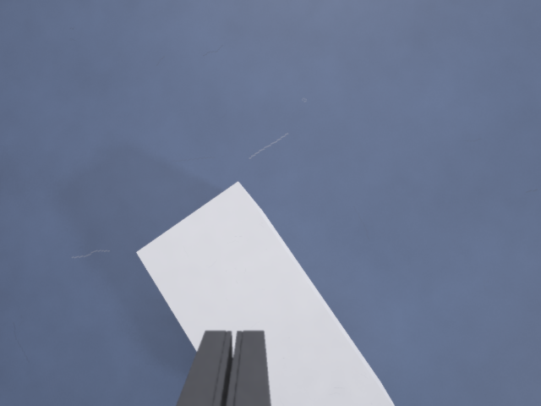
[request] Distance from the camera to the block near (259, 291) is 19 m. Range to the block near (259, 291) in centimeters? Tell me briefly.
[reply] I think there's been a mix-up: it looks like 19 cm, not 19 m.
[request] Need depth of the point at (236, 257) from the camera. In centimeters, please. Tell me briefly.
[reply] It's roughly 19 cm from the lens.
